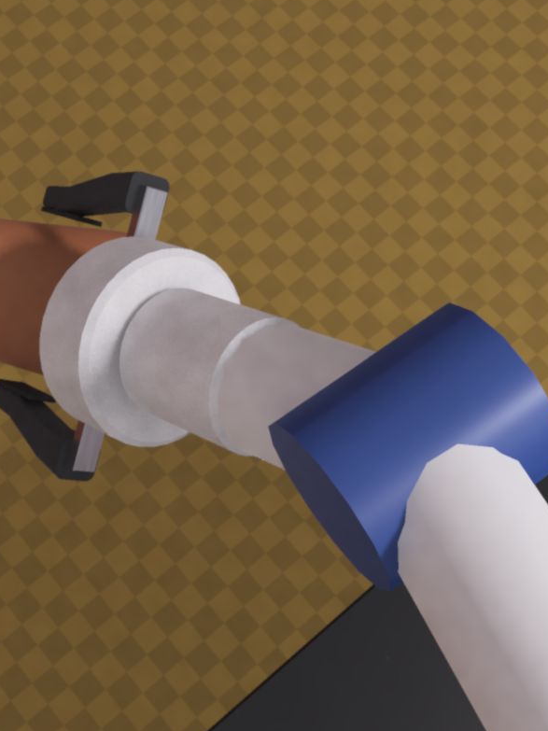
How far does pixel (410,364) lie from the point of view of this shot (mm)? 375 millimeters
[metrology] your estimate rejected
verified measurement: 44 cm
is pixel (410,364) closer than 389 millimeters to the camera no
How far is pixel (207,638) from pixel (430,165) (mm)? 929 millimeters
